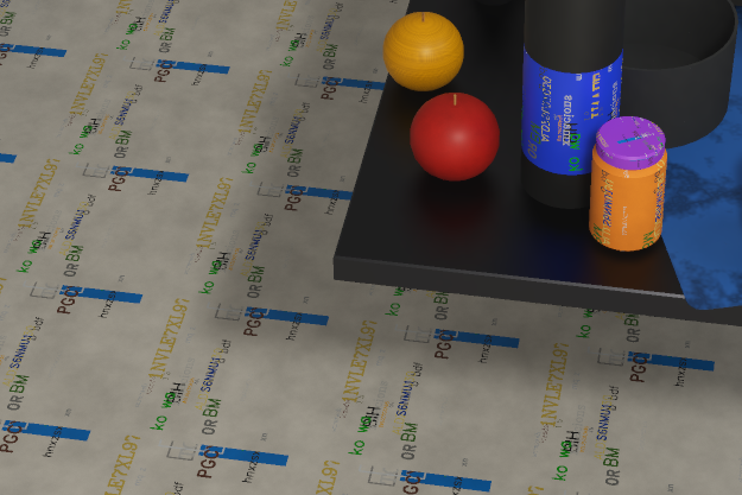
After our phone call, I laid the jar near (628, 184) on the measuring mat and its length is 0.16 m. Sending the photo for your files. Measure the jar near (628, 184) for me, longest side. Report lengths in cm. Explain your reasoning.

True size = 16.0 cm (as stated)
No estimate is needed, so the answer is 16.0 cm.
